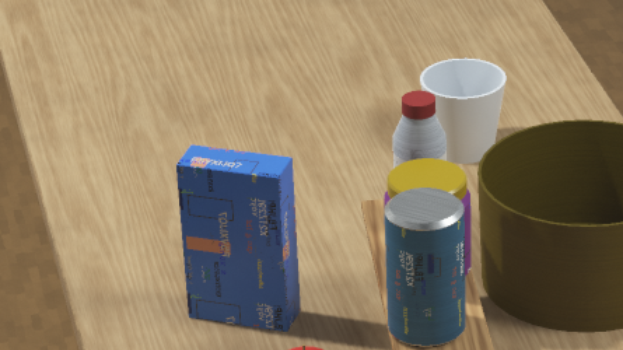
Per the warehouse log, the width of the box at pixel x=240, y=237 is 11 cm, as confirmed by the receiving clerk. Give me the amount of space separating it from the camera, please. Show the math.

Actual span ≈ 11.0 cm (from the question)
Endpoints: (182, 241), (296, 234)
Apparent span = √((296 − 182)² + (241 − 234)²) = 114 px
Focal length ≈ 2580 px
Distance = focal length × actual span ÷ apparent span = 2580 × 11.0 ÷ 114 = 248.9 cm
